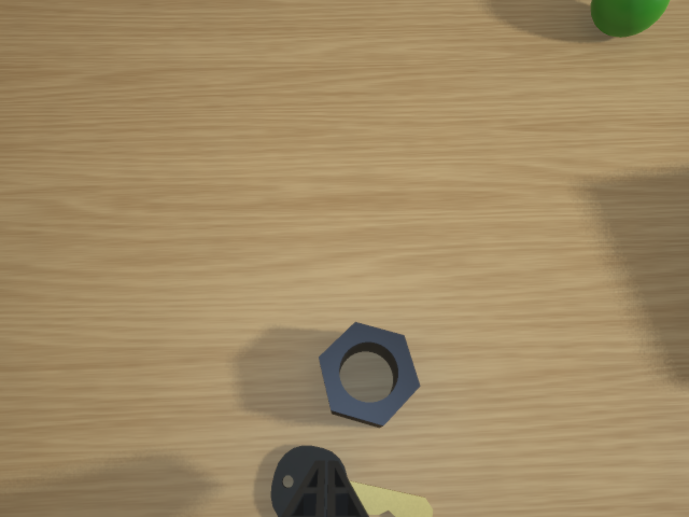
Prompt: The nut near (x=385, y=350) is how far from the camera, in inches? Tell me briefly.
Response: The range from the camera to the nut near (x=385, y=350) is 6.4 inches.

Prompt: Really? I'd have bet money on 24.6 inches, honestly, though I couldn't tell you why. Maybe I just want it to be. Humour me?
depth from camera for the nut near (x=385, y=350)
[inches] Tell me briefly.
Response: The nut near (x=385, y=350) is at a depth of 6.4 inches.

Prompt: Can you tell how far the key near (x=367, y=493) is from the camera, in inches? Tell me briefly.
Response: The key near (x=367, y=493) has a depth from the camera of 6.1 inches.

